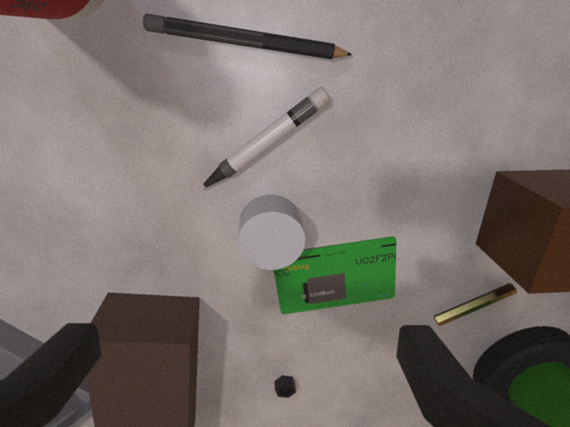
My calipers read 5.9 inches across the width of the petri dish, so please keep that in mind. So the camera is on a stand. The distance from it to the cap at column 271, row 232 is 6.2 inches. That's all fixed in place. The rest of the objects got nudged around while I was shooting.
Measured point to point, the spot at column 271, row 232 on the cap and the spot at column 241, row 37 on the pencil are 3.1 inches apart.
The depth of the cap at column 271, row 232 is 6.2 inches.
